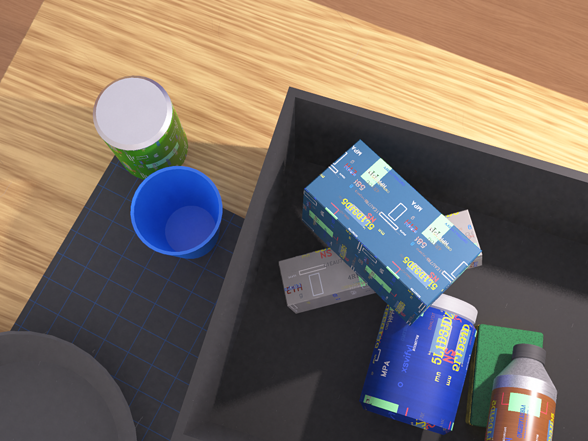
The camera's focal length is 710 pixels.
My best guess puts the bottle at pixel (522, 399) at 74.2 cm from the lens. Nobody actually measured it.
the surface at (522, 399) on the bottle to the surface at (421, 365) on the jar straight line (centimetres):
9.3
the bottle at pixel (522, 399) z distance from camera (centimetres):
62.1
